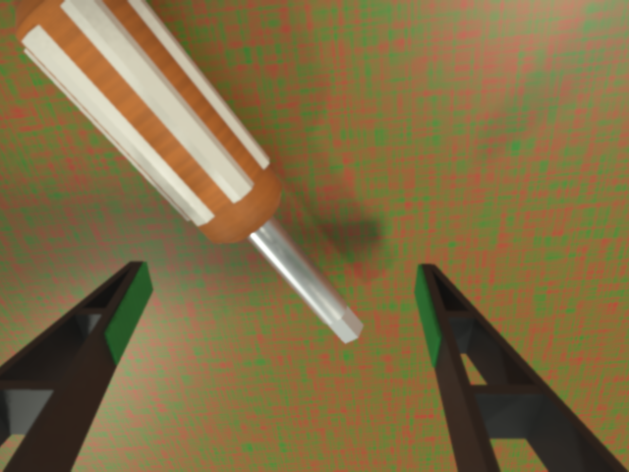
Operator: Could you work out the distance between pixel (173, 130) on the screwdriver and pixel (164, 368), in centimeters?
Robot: 10.6 centimetres
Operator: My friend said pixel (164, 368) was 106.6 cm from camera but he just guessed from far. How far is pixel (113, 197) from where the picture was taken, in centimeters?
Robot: 13.5 centimetres
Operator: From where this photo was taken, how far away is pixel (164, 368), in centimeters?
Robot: 17.4 centimetres
